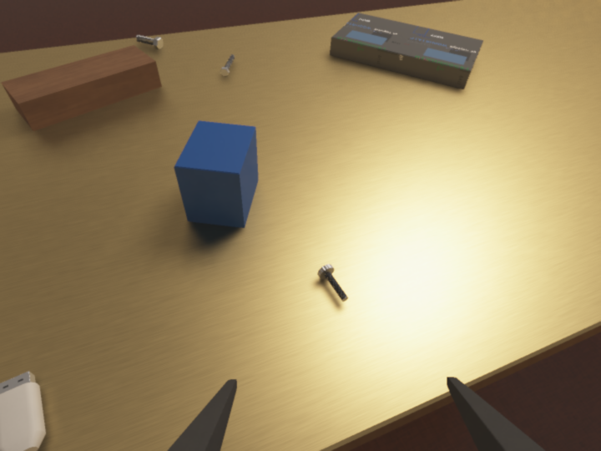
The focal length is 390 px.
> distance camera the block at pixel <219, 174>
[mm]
261
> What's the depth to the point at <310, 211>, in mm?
315
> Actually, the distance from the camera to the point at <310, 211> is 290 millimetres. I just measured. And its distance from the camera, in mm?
290
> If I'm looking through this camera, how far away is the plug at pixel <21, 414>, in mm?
180
